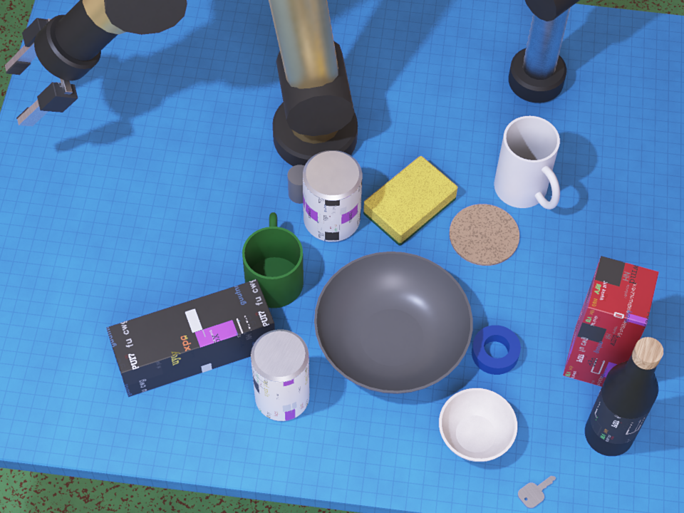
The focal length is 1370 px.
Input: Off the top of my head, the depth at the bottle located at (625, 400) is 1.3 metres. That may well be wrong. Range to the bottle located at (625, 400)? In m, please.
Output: 1.5 metres from the camera.
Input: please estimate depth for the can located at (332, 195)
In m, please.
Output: 1.68 metres from the camera.
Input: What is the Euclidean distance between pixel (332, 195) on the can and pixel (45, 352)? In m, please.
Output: About 0.4 metres.
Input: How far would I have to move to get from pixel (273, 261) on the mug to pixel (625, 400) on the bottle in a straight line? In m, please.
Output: Approximately 0.49 metres.
